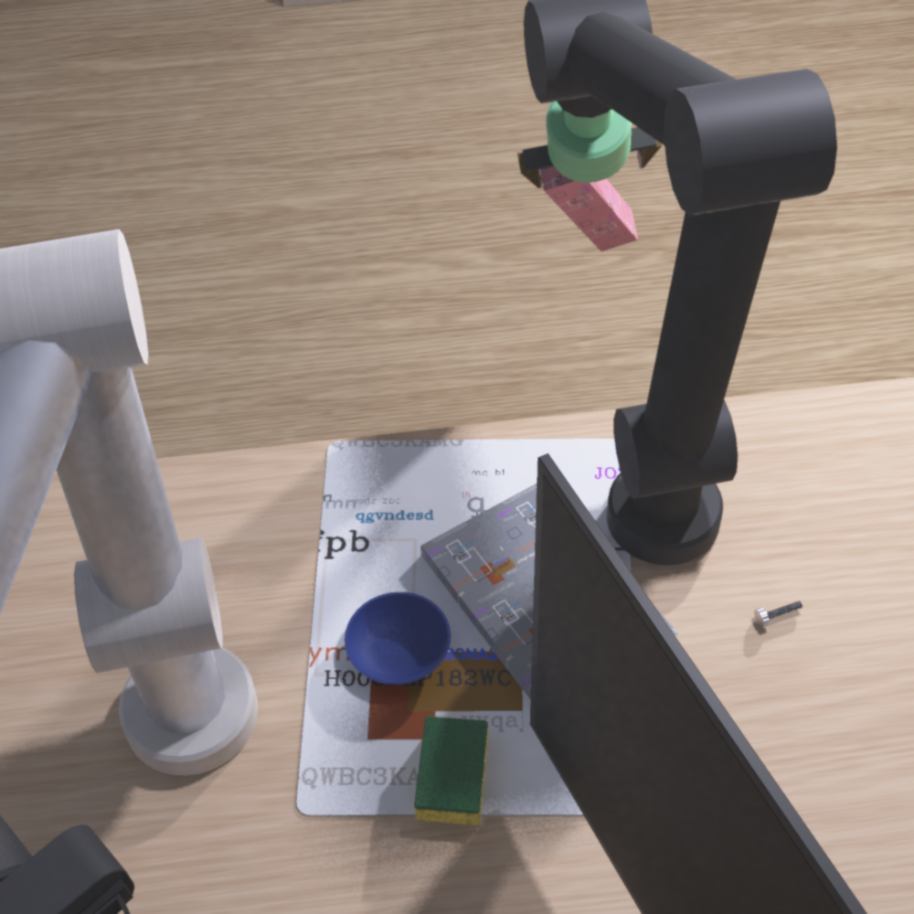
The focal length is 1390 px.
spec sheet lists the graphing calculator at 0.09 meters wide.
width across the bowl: 0.1 meters
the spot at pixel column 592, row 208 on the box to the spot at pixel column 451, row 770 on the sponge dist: 0.63 meters
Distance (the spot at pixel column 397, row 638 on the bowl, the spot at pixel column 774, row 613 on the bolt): 0.36 meters
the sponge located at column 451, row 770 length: 0.09 meters
